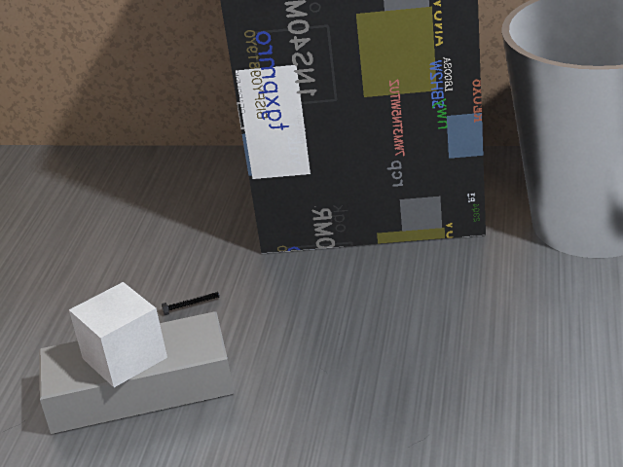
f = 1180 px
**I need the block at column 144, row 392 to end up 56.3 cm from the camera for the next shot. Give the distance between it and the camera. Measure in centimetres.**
45 cm.

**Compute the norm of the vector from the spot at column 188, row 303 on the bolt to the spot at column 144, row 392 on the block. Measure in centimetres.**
I get 6.7 cm.

